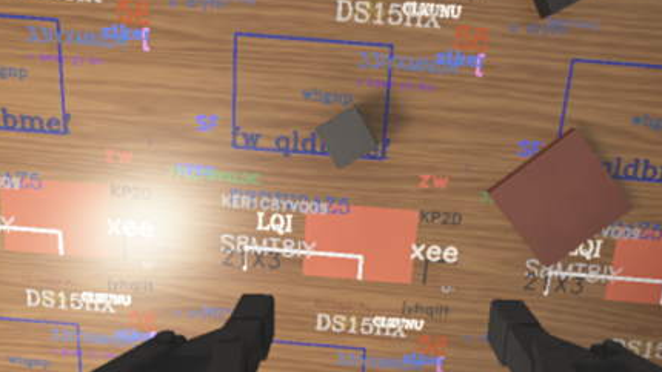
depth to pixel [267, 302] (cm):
14
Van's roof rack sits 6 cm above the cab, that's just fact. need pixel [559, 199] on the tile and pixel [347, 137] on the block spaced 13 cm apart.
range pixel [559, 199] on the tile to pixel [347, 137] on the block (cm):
18
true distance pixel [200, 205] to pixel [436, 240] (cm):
21
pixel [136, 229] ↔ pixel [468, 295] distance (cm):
30
